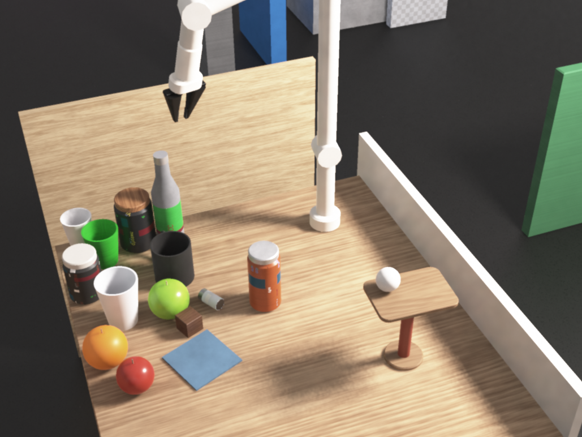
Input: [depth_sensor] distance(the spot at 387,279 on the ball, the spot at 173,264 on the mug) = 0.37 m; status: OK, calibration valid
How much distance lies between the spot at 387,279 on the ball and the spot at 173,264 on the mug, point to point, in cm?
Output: 37
